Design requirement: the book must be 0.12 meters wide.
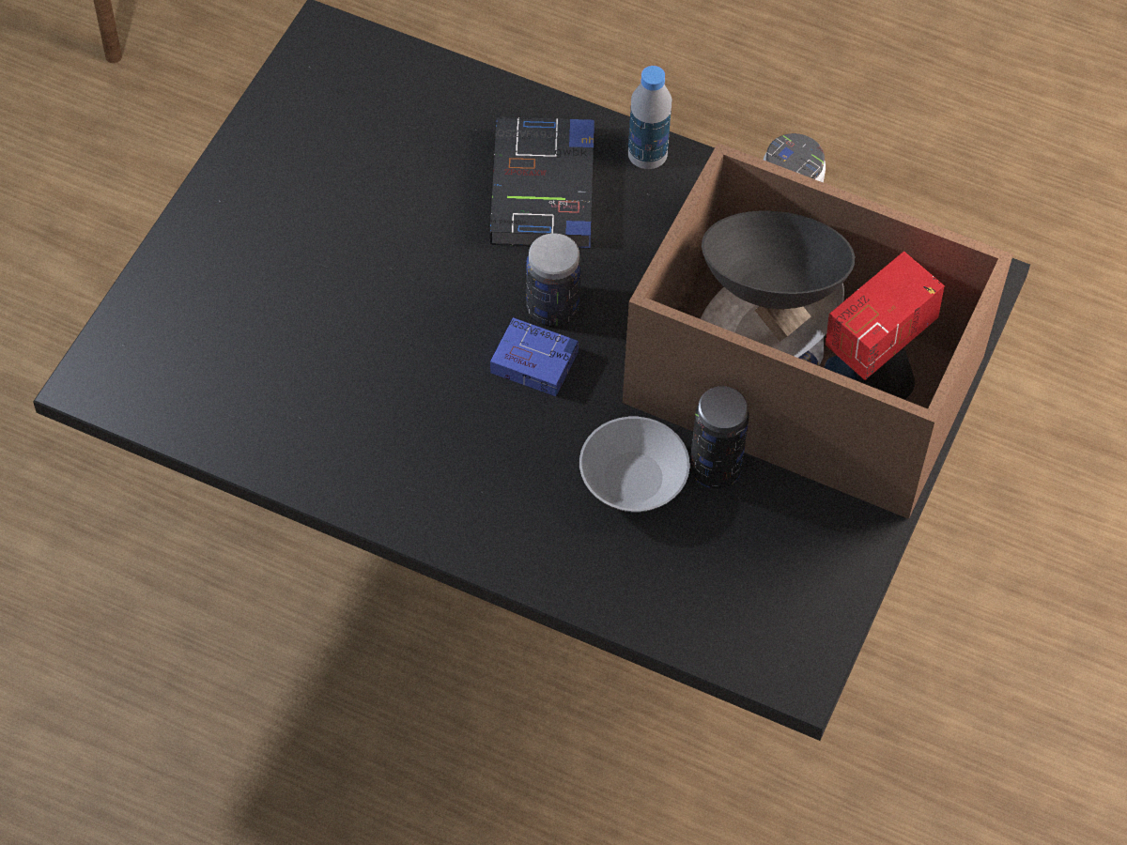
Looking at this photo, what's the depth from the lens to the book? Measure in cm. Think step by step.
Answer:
Actual span ≈ 12.8 cm
Edges: (493, 180), (592, 184)
Span in pixels = √((592 - 493)² + (184 - 180)²) = 99 px
Focal length ≈ 2510 px
Distance from the camera = focal length · actual span / span in pixels = 2510 · 12.8 / 99 = 324.5 cm
